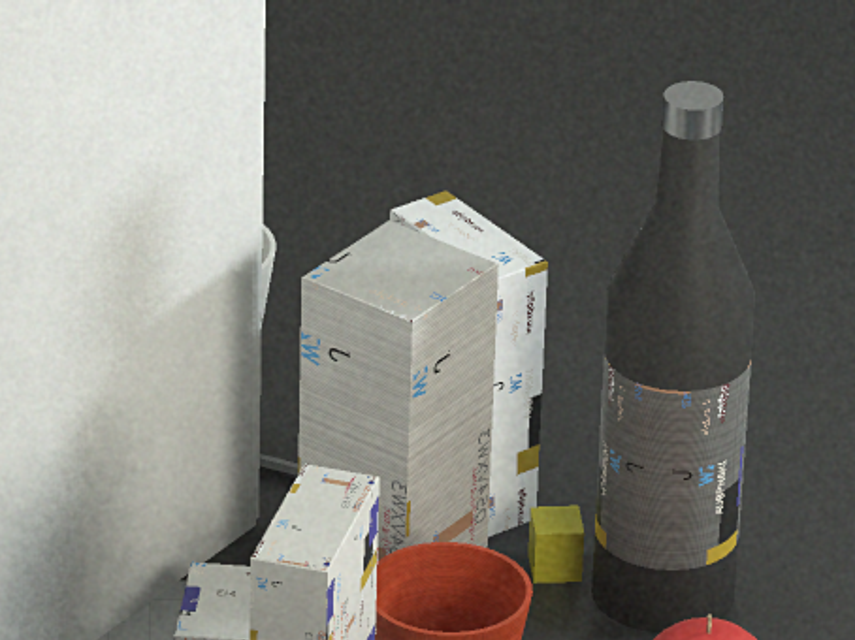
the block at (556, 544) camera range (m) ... 3.06
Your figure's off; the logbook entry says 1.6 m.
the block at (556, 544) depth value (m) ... 1.6
